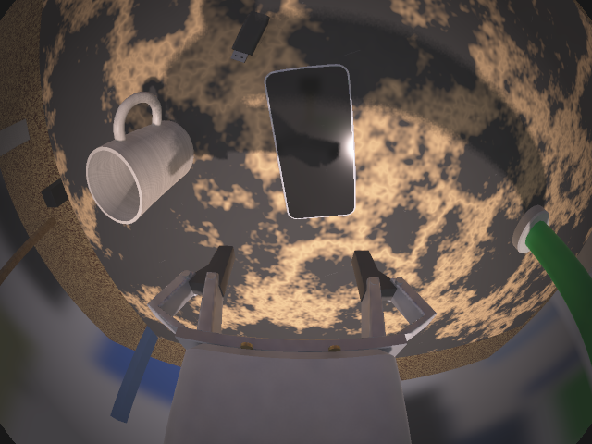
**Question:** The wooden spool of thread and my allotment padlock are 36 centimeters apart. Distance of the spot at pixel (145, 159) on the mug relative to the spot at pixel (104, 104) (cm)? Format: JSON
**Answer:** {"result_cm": 15.8}

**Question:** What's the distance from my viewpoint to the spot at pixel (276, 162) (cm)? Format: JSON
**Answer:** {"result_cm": 21.9}

